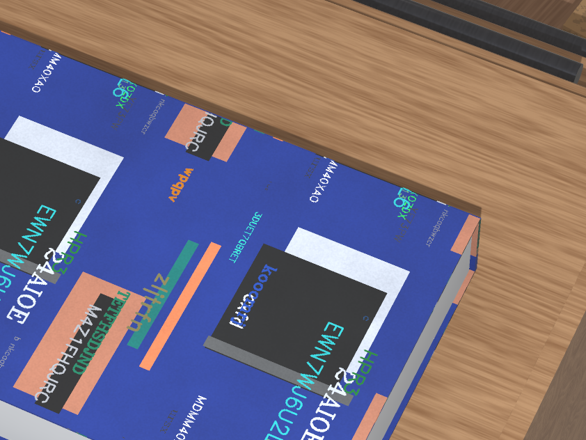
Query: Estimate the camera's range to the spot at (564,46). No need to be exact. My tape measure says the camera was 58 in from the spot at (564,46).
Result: 58 in
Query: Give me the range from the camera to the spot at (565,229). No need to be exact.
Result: 47 in
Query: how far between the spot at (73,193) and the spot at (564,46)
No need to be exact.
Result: 17 in
